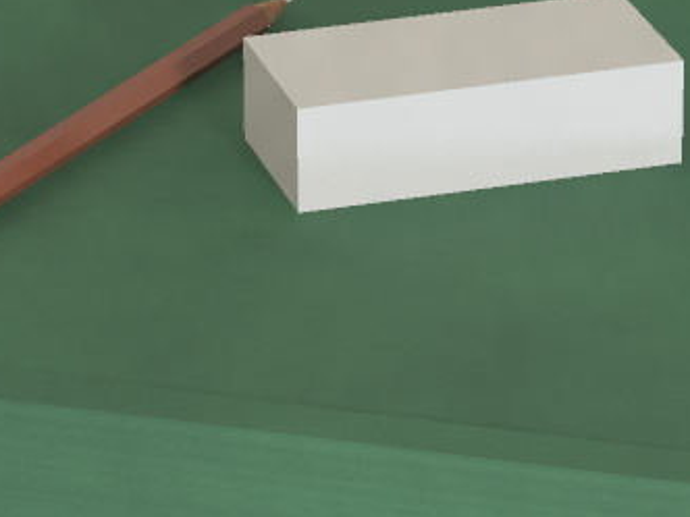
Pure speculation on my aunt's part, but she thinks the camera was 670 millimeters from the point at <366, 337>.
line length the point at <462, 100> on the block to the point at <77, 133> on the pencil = 78 millimeters
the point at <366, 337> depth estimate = 997 millimeters
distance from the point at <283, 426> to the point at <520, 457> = 43 millimeters
